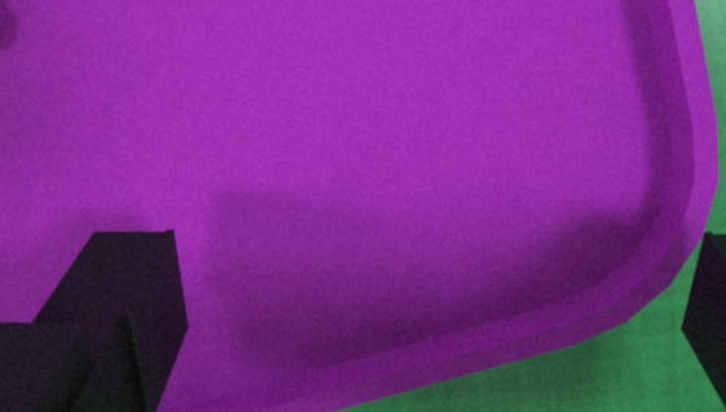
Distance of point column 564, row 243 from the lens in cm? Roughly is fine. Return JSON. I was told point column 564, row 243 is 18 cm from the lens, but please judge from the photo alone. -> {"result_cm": 16}
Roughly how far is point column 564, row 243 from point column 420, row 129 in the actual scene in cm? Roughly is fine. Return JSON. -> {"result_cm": 4}
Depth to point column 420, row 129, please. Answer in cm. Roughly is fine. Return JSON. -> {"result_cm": 16}
